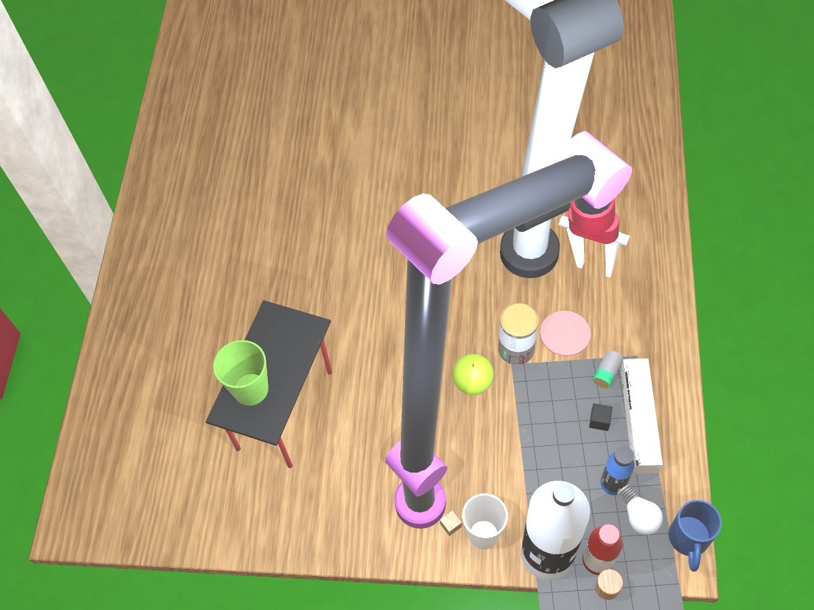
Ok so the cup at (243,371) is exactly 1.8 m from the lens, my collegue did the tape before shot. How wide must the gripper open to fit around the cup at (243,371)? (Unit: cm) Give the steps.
Depth ≈ 180.0 cm (given)
Endpoints: (224, 347), (267, 394)
Apparent size = √((267 - 224)² + (394 - 347)²) = 64 px
Focal length ≈ 1030 px
Real size = depth × apparent size / focal length = 180.0 × 64 / 1030 = 11.2 cm
